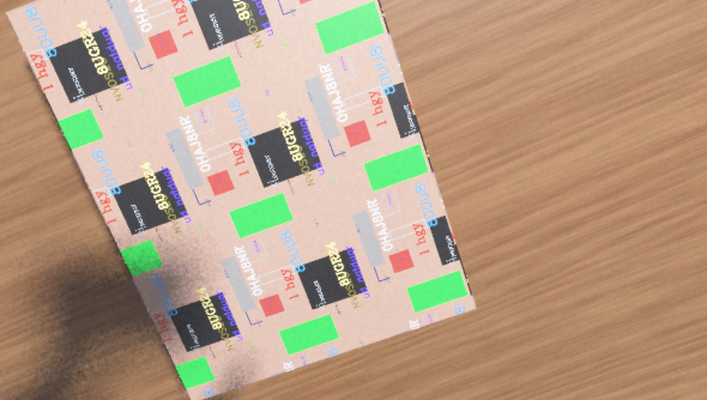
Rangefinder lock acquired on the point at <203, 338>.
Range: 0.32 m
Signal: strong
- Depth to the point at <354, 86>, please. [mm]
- about 292 millimetres
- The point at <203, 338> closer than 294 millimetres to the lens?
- no
